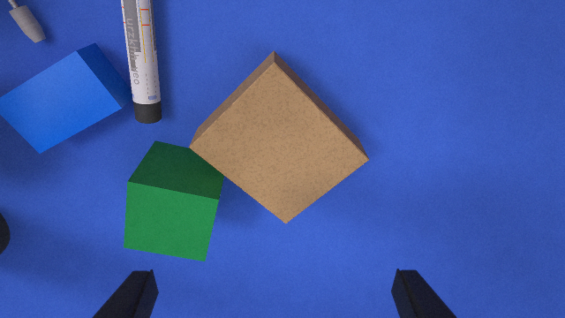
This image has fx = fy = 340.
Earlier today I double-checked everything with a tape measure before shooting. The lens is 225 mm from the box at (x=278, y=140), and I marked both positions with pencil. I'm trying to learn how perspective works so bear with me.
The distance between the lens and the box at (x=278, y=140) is 225 mm.
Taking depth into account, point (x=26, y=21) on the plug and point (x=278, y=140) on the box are 172 mm apart.
